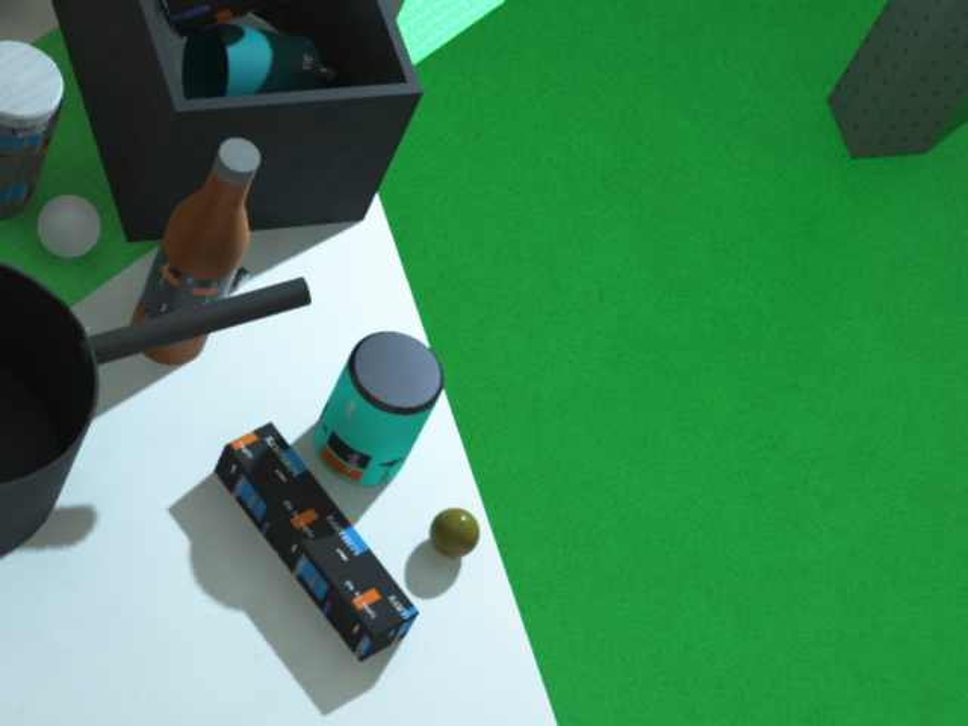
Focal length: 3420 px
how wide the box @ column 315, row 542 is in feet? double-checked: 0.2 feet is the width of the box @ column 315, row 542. 0.2 feet
